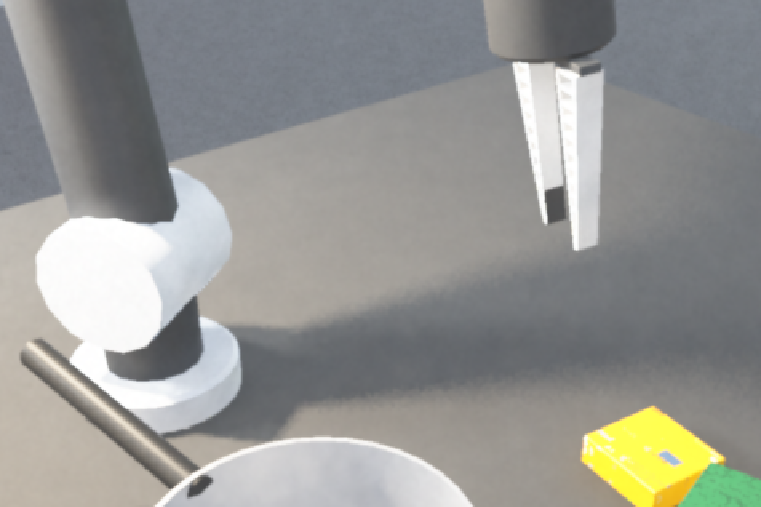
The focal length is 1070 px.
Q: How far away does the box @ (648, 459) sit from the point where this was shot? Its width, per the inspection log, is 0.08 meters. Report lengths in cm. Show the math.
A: Actual size = 8.0 cm, as given
Endpoints: (612, 425), (688, 489)
Apparent size = √((688 − 612)² + (489 − 425)²) = 99 px
Distance from the camera = focal length × actual size / apparent size = 1070 × 8.0 / 99 = 86.5 cm
